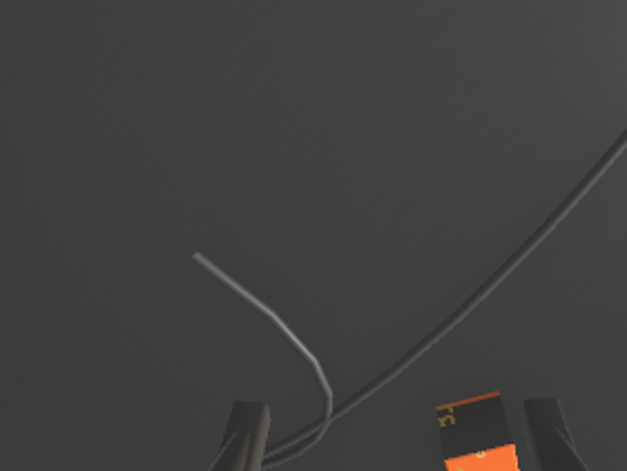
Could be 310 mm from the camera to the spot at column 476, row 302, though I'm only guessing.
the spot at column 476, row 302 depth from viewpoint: 261 mm.
